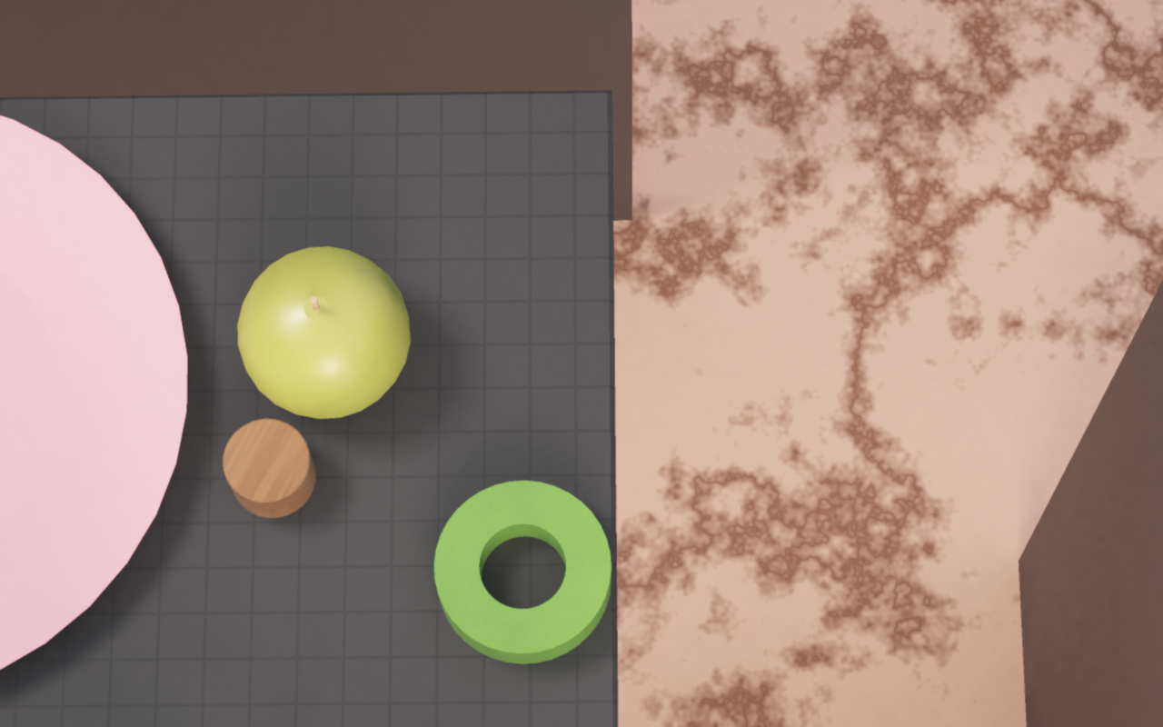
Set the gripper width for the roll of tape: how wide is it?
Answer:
Around 6.5 cm
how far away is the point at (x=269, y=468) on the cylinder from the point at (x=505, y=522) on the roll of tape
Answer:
Around 8.9 cm
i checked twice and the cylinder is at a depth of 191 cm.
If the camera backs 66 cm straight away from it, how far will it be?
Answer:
257 cm
